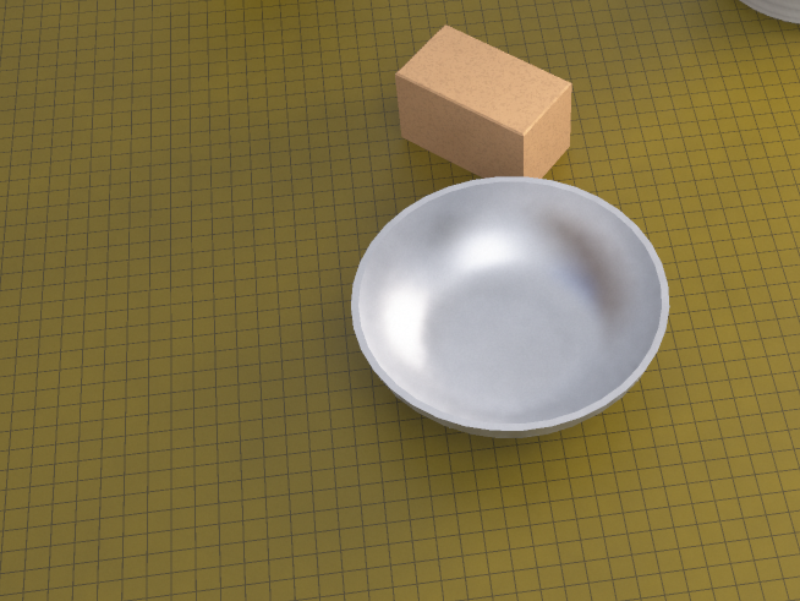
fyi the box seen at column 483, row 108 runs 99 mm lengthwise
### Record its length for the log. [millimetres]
99 mm.

